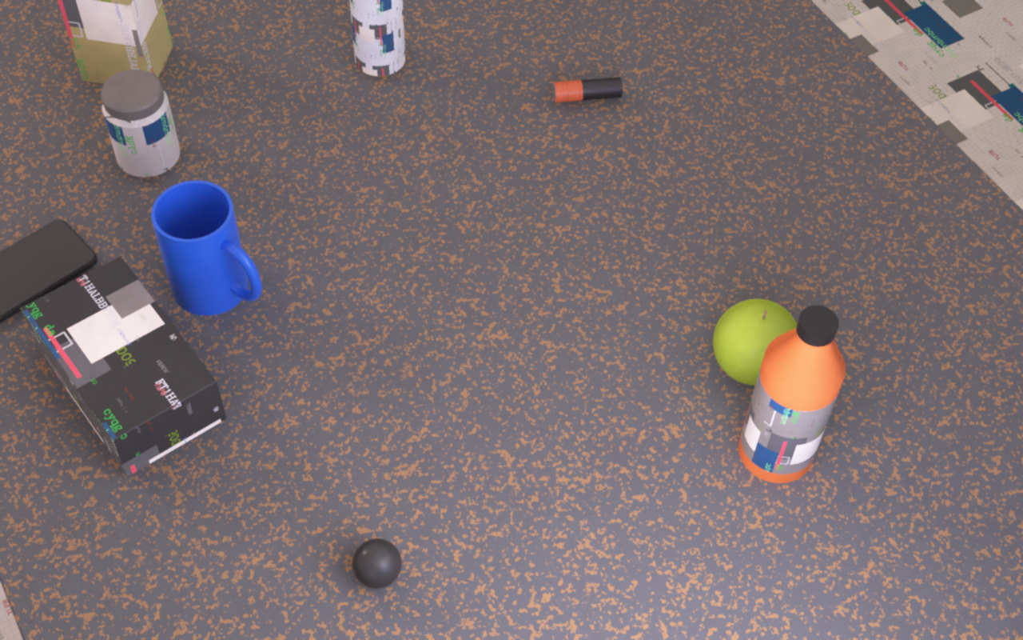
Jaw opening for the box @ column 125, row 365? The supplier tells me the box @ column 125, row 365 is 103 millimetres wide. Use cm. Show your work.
Physical size = 10.3 cm, as given
There's nothing to calculate: the width is 10.3 cm.
